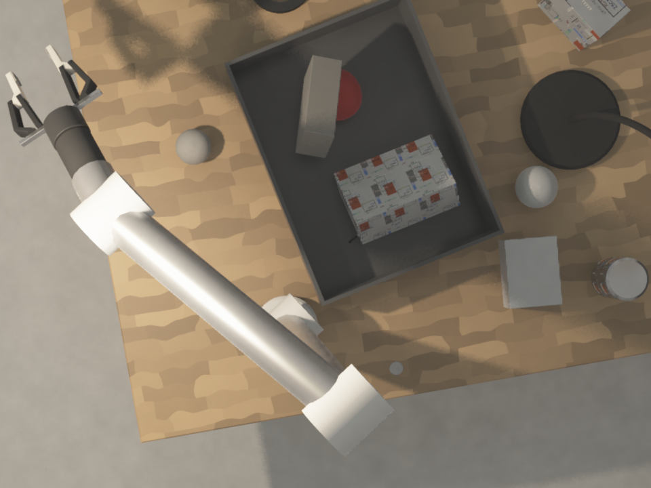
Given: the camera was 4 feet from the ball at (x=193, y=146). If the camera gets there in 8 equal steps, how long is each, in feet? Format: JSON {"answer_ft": 0.5}
